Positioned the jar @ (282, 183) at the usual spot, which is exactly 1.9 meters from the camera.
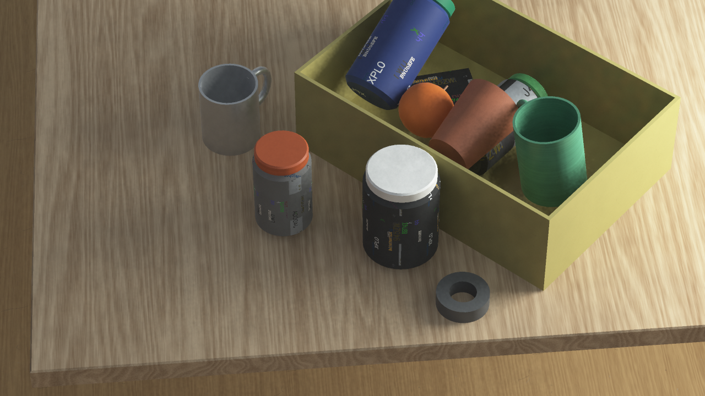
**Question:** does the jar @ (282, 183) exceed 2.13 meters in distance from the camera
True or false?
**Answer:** False.

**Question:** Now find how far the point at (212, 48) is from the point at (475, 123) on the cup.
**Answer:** 0.33 meters.

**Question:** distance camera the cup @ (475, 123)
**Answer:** 1.91 meters.

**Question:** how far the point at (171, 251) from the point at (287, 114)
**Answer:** 0.2 meters.

